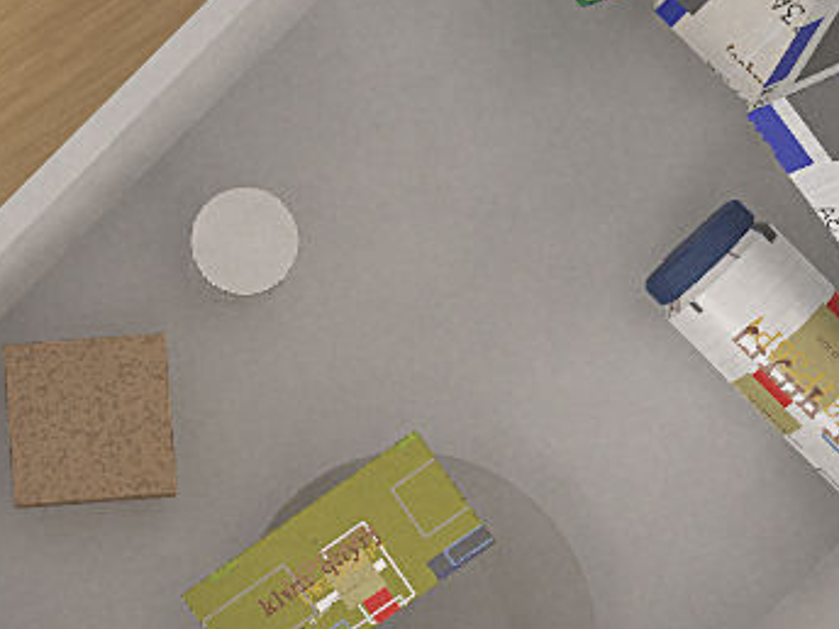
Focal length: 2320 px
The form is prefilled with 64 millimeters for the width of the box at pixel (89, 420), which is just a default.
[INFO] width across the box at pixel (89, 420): 77 millimeters.
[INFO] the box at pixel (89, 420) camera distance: 1117 millimeters.
